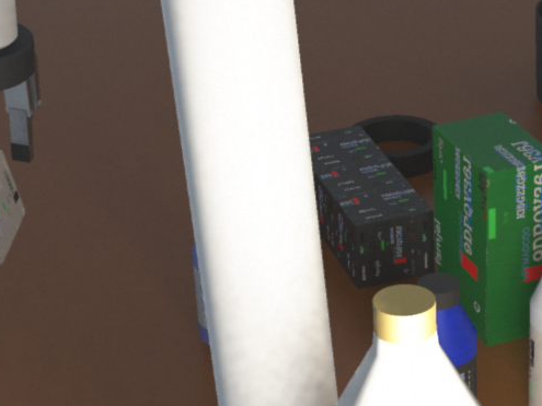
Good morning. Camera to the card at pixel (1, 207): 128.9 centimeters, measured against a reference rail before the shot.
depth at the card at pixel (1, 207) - 128.9 centimeters
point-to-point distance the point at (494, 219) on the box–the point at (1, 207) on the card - 38.7 centimeters
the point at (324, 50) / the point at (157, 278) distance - 54.2 centimeters
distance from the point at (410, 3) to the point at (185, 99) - 119.3 centimeters
